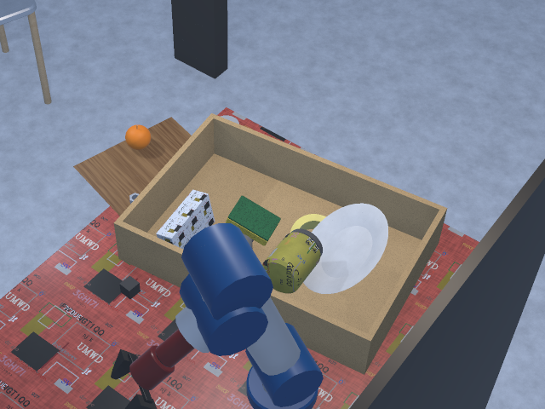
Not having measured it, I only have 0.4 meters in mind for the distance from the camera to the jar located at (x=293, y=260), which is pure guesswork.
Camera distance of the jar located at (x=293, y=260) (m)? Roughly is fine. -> 1.9
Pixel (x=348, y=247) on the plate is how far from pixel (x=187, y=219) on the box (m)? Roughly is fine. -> 0.4
